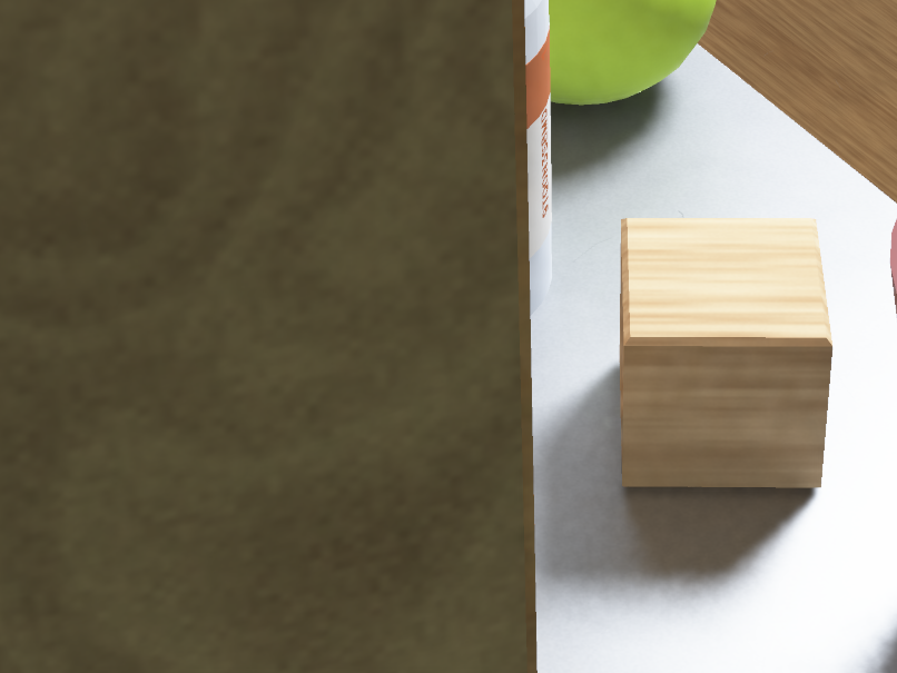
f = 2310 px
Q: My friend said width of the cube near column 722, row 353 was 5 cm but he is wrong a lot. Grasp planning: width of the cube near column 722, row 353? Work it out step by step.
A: Distance from the camera ~ 41.0 cm
Endpoints: (620, 353), (831, 353)
Size in pixels = 831 - 620 = 211 px
Actual size = distance from the camera * size in pixels / focal length = 41.0 * 211 / 2310 = 3.7 cm
